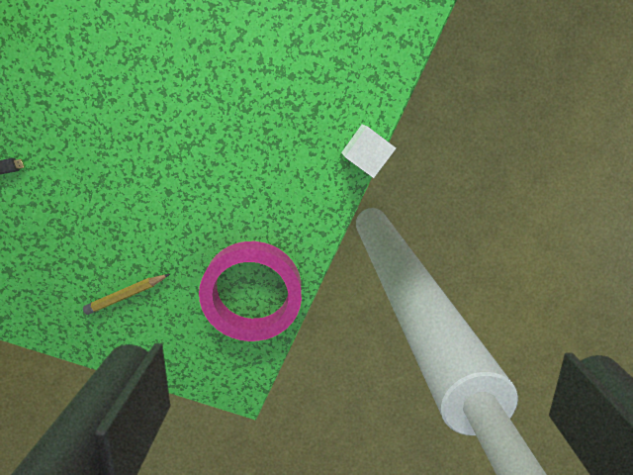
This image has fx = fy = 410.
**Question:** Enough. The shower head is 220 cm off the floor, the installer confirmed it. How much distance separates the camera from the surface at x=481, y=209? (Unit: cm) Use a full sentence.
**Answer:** Along the camera's viewing axis, the surface at x=481, y=209 is 117.6 centimetres out.

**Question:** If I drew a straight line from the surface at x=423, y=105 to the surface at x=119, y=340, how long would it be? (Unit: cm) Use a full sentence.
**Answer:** The vector from the surface at x=423, y=105 to the surface at x=119, y=340 has a length of 92.8 centimetres.

